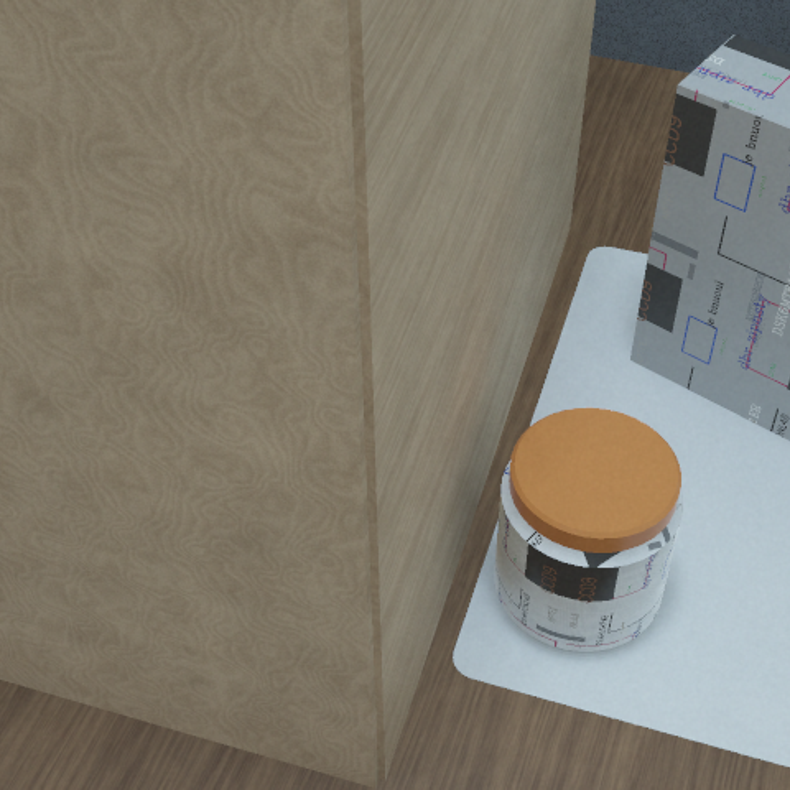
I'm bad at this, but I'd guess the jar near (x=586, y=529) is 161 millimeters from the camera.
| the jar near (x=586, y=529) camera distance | 603 millimeters |
